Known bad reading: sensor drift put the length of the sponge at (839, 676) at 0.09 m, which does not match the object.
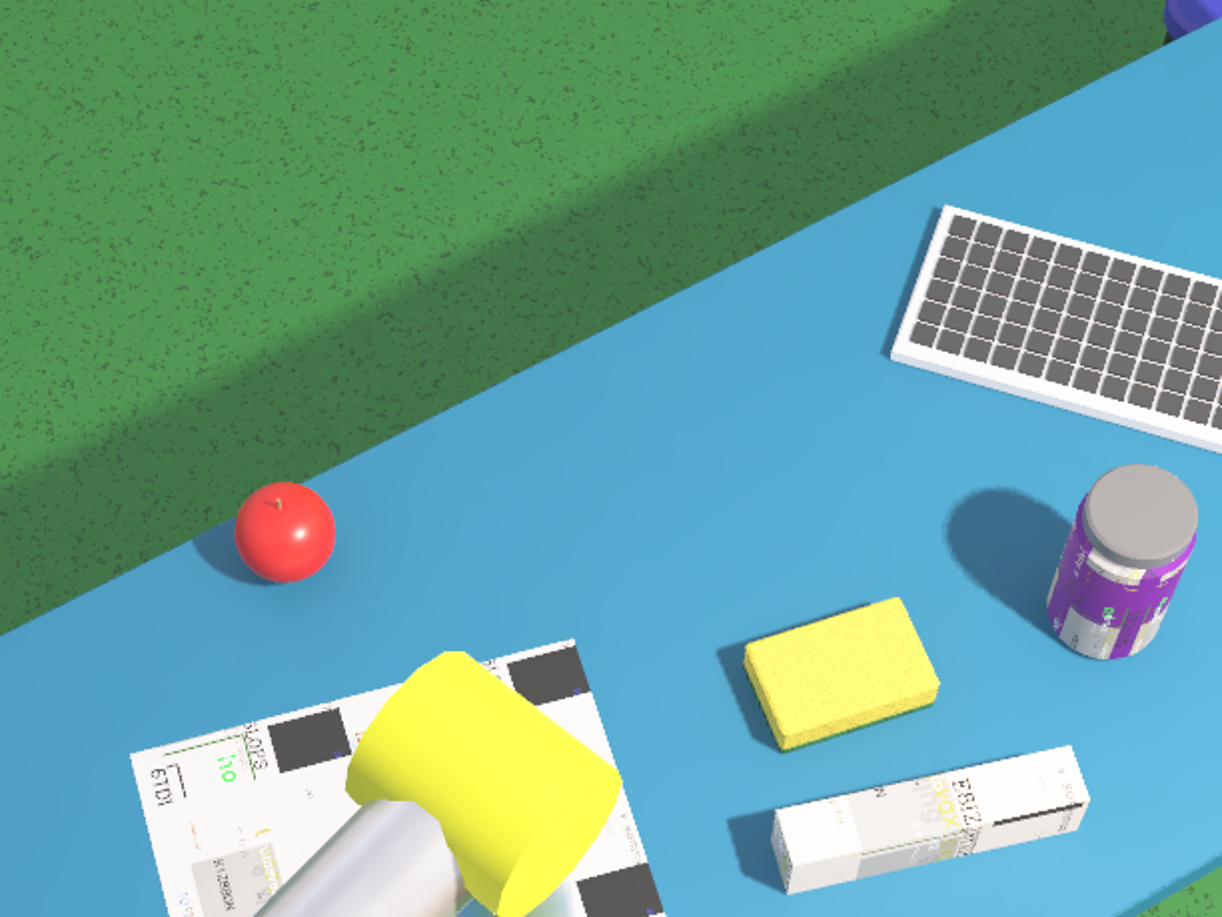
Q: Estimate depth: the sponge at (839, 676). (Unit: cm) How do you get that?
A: True span ≈ 11.2 cm
Edges: (758, 701), (923, 648)
Span in pixels = sqrt((923 - 758)^2 + (701 - 648)^2) = 173 px
Focal length ≈ 2530 px
Depth = focal length * true span / span in pixels = 2530 * 11.2 / 173 = 163.8 cm
